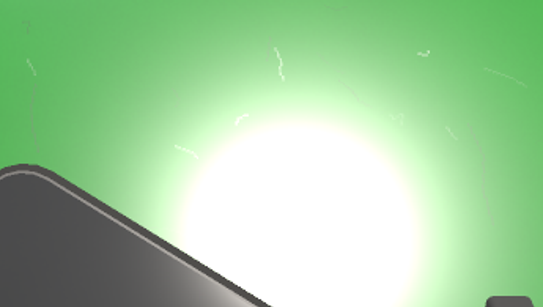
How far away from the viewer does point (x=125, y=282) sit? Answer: 16.8 cm
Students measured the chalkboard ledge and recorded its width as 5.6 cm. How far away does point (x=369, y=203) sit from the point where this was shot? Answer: 18.4 cm
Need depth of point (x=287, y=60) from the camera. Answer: 18.7 cm
